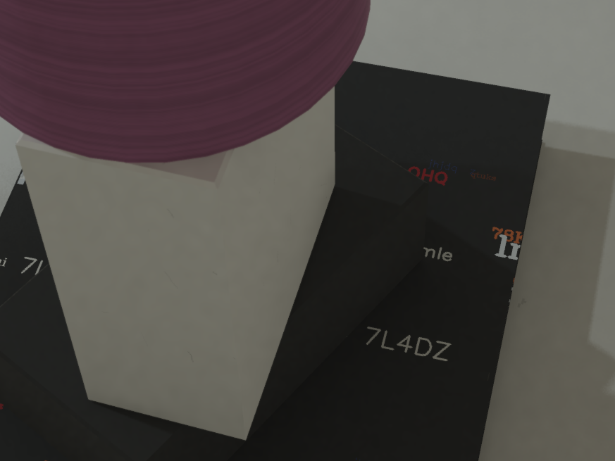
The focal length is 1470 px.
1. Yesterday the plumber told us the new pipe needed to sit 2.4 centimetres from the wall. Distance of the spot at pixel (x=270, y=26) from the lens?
Looks like 23 centimetres.
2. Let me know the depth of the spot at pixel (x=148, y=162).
24 centimetres.
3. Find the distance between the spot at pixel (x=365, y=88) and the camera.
Approximately 42 centimetres.
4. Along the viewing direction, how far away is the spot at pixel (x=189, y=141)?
The depth is 24 centimetres.
